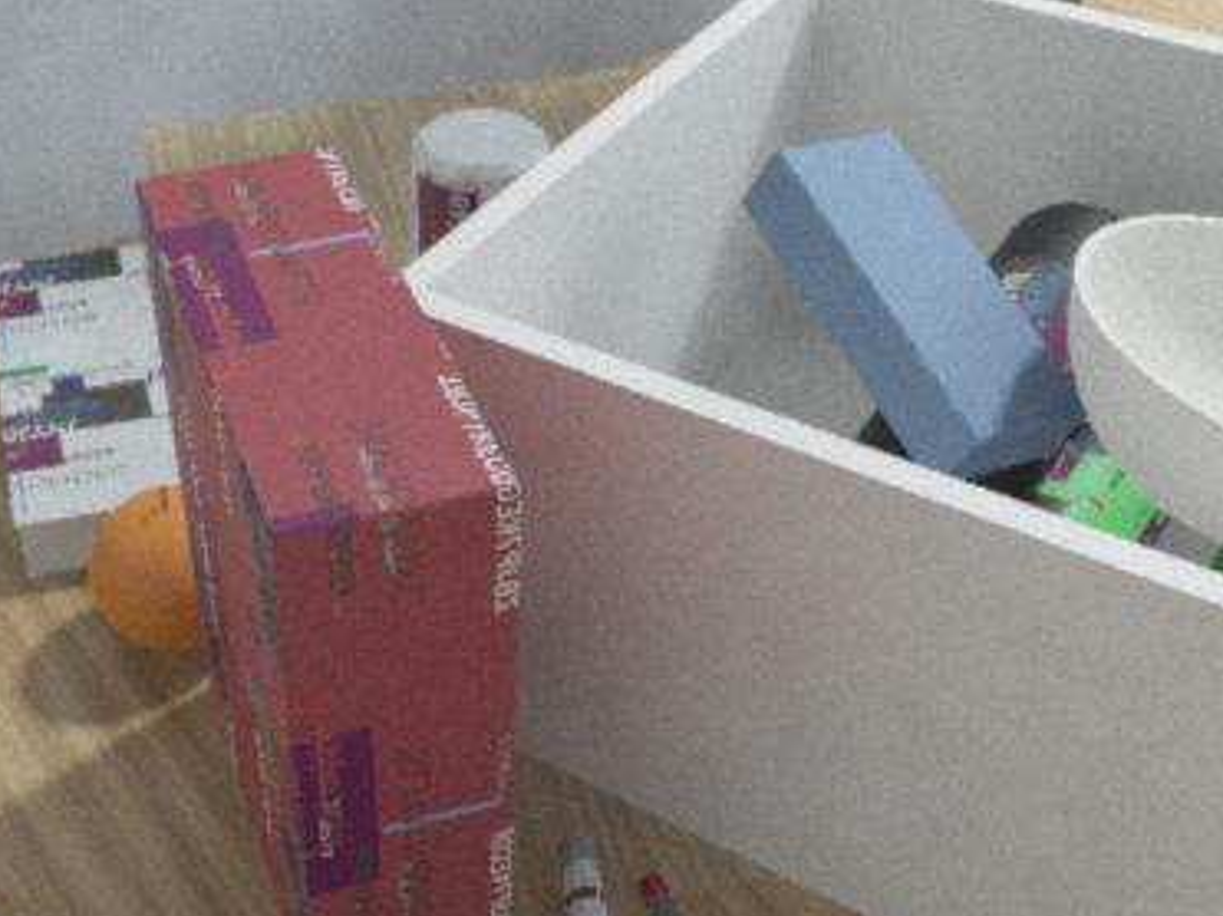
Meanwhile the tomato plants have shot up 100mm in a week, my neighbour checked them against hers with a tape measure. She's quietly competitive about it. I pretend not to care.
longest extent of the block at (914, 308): 125mm
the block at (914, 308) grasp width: 56mm
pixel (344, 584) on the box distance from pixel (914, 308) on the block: 248mm
